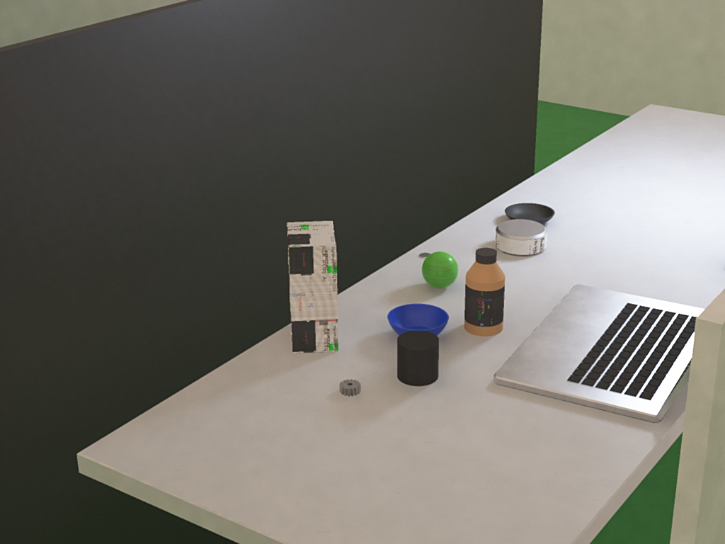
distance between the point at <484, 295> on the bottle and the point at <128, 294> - 0.57 m.
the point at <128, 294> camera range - 1.88 m.
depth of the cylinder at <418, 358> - 1.56 m.
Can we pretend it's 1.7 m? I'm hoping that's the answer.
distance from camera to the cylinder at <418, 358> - 1.56 m.
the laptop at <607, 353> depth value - 1.63 m.
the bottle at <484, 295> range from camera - 1.68 m.
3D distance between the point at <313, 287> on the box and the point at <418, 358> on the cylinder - 0.18 m.
